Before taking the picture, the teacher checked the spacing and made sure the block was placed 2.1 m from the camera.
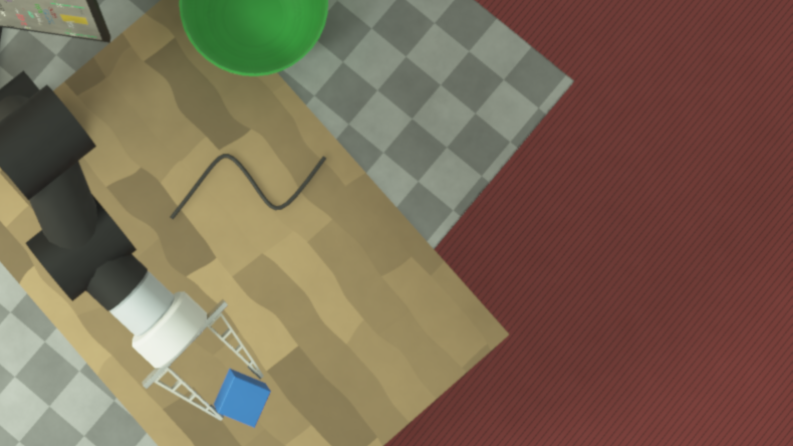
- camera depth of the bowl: 2.52 m
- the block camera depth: 2.1 m
